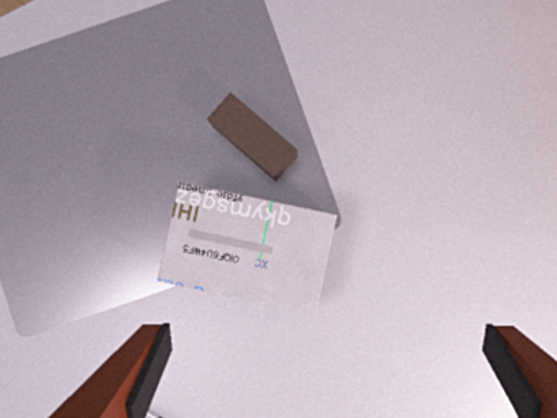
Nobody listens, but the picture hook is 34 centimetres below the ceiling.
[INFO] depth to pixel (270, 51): 51.6 centimetres
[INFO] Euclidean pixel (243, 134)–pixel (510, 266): 28.6 centimetres
